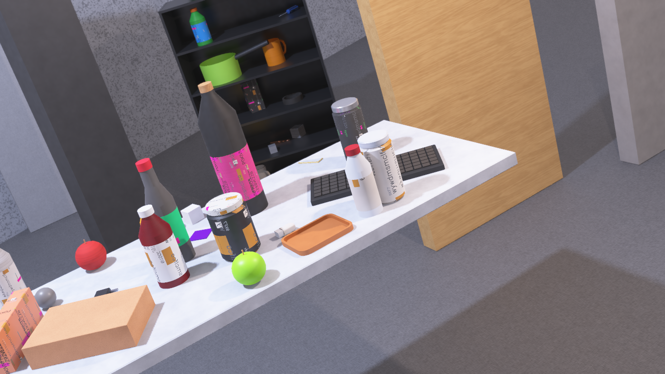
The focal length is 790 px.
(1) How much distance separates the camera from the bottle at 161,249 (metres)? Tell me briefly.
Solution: The bottle at 161,249 sits about 1.55 m away.
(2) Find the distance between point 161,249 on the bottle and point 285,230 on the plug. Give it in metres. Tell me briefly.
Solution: Roughly 0.26 m.
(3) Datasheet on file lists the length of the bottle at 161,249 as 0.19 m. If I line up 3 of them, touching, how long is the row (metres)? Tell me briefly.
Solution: That comes to 0.57 m.
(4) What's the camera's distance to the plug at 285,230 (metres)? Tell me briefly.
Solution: It's 1.8 m away.
